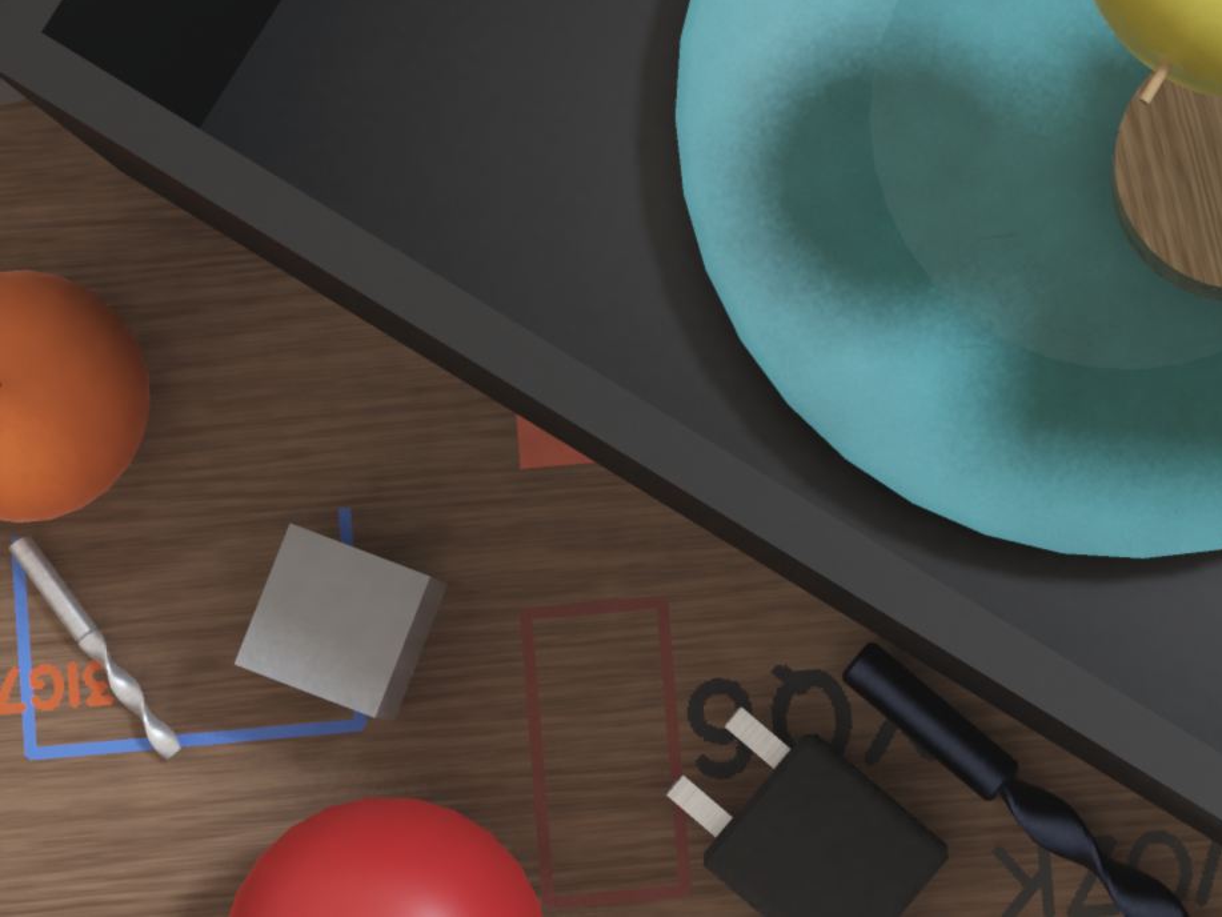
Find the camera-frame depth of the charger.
99.4 centimeters.
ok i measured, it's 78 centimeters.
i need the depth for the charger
78 centimeters.
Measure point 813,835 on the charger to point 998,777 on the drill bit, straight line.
3.8 centimeters.
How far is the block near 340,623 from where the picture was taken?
77.4 centimeters.
